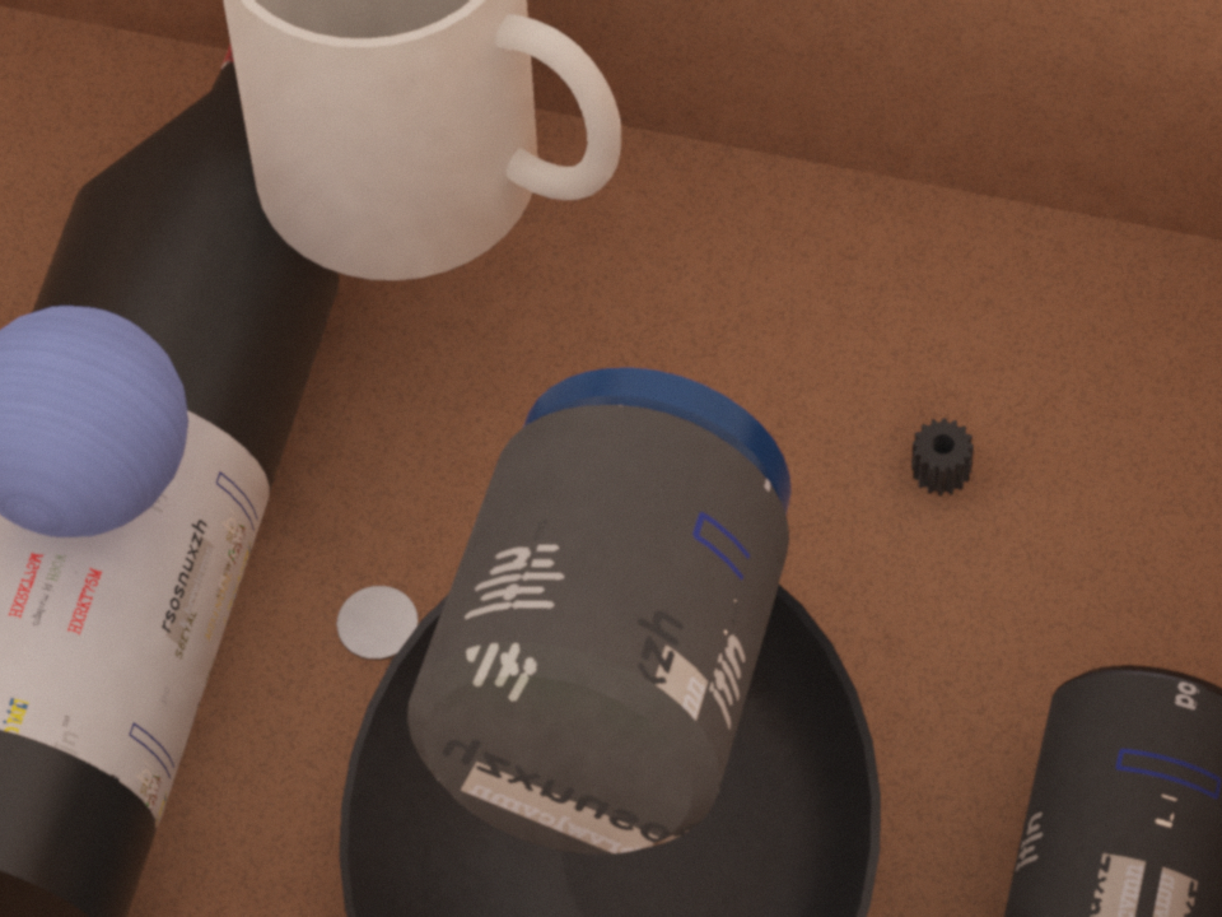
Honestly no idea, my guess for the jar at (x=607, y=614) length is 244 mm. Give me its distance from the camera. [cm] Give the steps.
Actual size: about 13.3 cm
Endpoints: (532, 842), (686, 378)
Size in pixels = sqrt((686 - 532)^2 + (842 - 378)^2) = 489 px
Focal length: about 3780 px
Depth = focal length * actual size / size in pixels = 3780 * 13.3 / 489 = 102.8 cm
